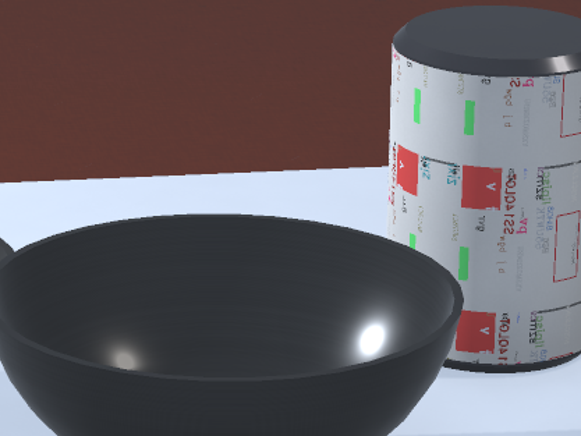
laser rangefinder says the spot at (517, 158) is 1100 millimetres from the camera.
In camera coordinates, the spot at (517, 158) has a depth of 1100 millimetres.
